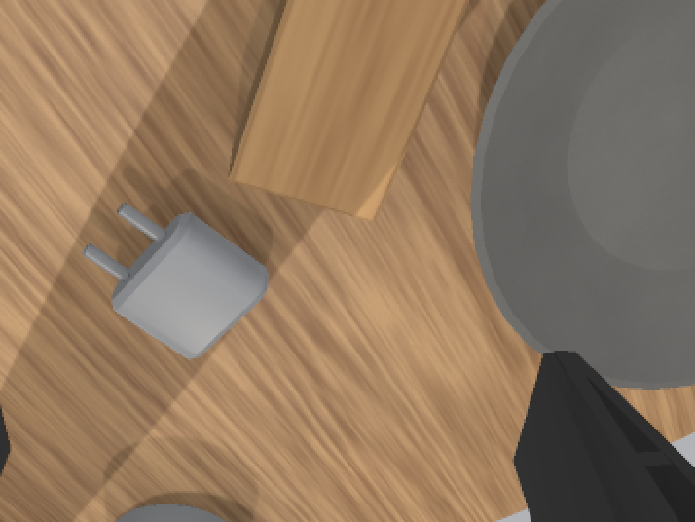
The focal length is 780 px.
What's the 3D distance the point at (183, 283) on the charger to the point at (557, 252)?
approx. 11.7 cm
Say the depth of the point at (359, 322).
approx. 26.2 cm
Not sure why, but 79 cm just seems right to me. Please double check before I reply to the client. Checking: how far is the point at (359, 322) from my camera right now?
approx. 26.2 cm
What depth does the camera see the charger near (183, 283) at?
approx. 22.9 cm
